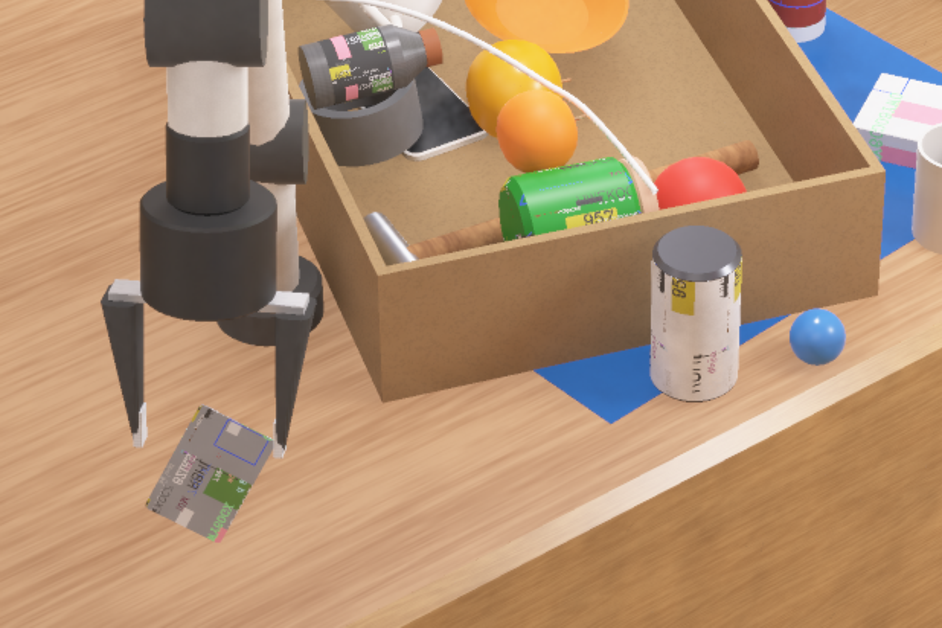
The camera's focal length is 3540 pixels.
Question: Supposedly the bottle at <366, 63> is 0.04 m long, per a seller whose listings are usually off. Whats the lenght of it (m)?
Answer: 0.11 m

